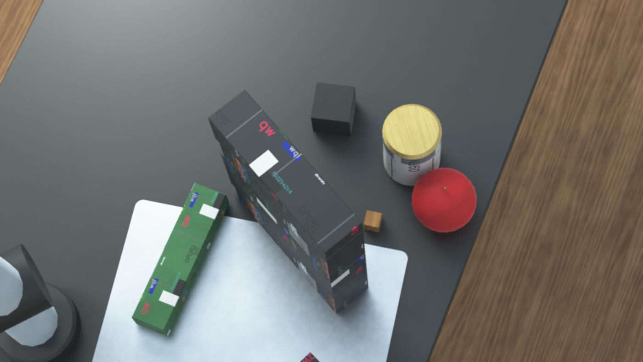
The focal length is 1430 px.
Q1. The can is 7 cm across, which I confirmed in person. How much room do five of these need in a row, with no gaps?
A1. 35 cm

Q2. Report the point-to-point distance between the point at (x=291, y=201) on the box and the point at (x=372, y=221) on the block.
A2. 28 cm

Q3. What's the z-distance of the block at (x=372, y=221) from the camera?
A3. 181 cm

